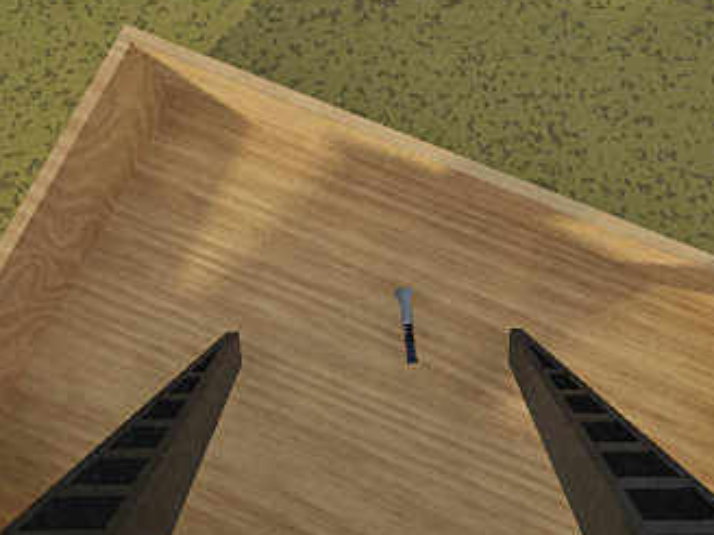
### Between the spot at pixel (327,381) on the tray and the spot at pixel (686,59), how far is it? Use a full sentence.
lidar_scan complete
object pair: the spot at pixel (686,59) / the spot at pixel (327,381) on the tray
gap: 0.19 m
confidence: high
The spot at pixel (327,381) on the tray and the spot at pixel (686,59) are 0.19 m apart.

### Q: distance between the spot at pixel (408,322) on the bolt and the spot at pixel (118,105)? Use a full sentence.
Taking depth into account, the spot at pixel (408,322) on the bolt and the spot at pixel (118,105) are 0.121 m apart.

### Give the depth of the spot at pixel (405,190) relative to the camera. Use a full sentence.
The distance between the lens and the spot at pixel (405,190) is 0.183 m.

